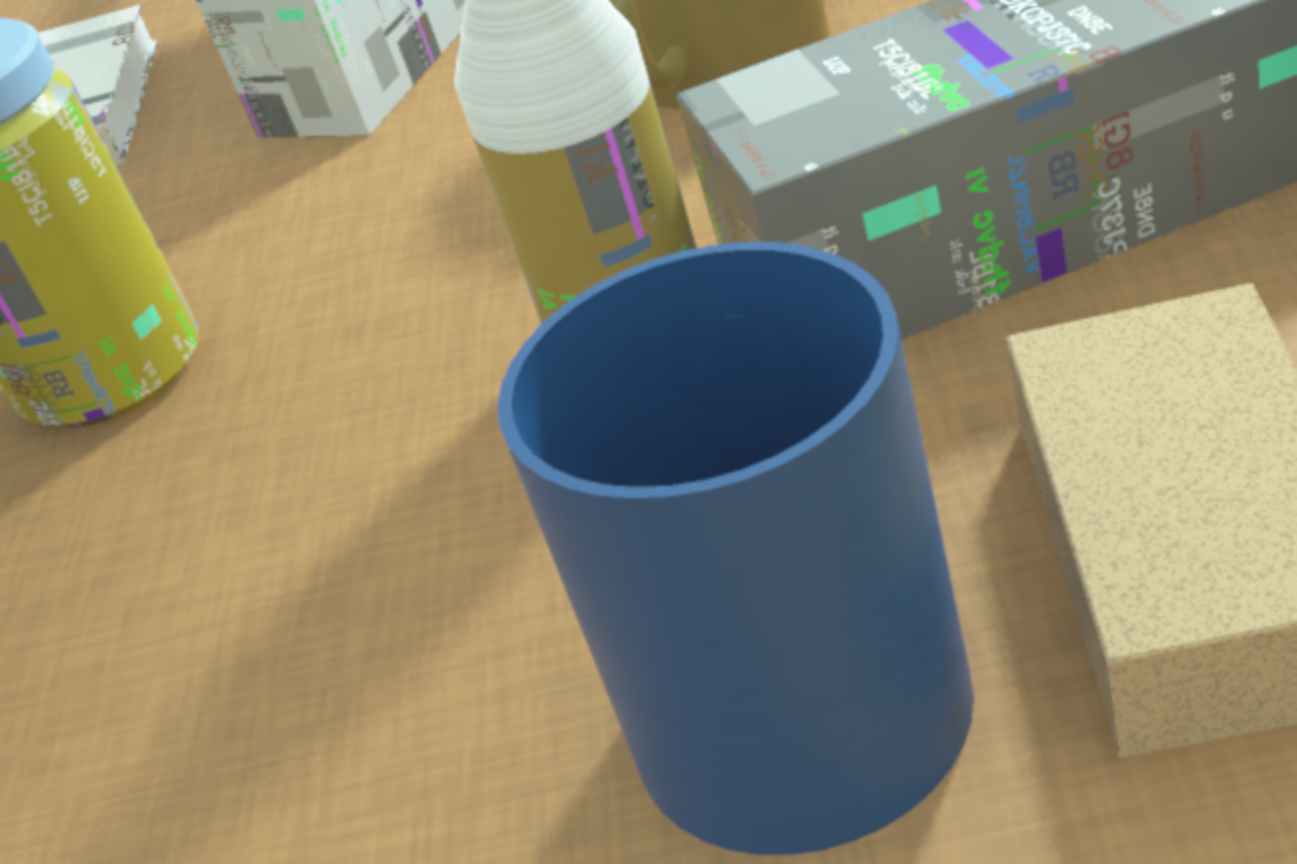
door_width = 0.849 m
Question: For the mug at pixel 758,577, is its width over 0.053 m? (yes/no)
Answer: yes

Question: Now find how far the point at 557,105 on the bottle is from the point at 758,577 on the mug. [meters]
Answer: 0.194 m

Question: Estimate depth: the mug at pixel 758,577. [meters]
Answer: 0.346 m

